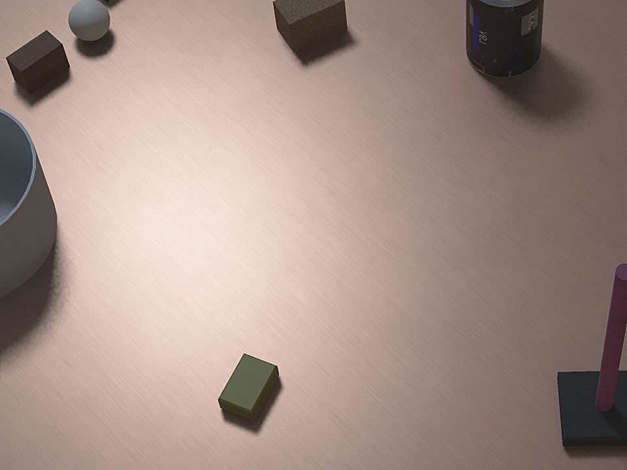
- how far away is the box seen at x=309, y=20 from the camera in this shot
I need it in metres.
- 1.48m
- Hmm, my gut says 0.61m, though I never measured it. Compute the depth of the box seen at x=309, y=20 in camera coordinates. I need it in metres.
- 1.48m
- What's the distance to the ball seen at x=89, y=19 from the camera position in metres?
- 1.5m
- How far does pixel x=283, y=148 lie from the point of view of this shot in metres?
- 1.44m
